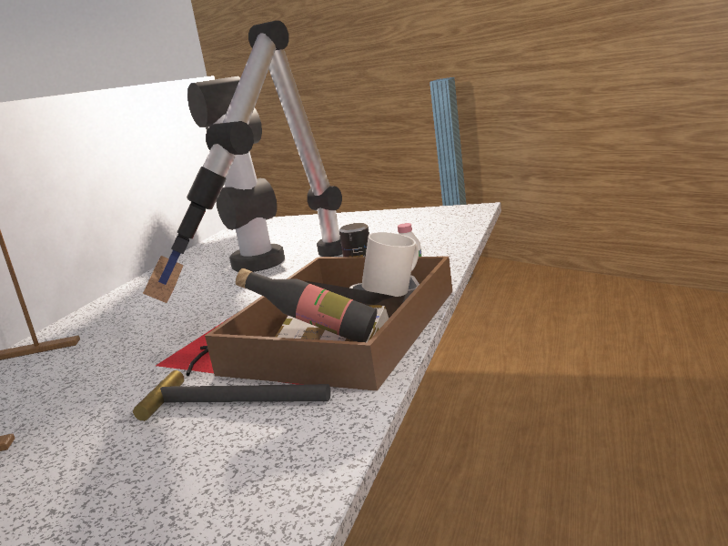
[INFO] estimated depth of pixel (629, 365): 2468 mm
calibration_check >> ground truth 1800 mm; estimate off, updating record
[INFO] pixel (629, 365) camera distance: 1800 mm
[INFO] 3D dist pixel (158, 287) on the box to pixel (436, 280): 381 mm
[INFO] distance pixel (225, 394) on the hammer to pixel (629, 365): 1441 mm
